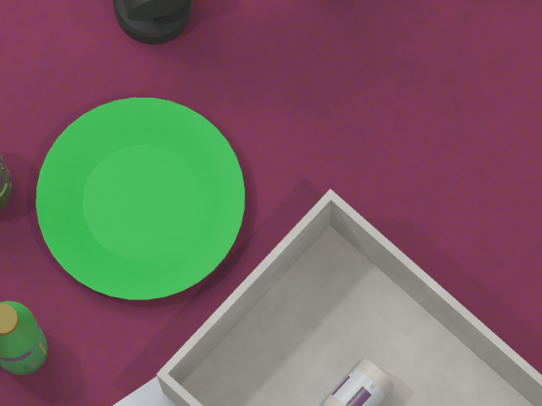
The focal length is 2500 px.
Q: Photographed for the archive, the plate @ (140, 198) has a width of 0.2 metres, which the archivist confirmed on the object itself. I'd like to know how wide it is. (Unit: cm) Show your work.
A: True size = 20.0 cm (as stated)
Answer: 20.0 cm
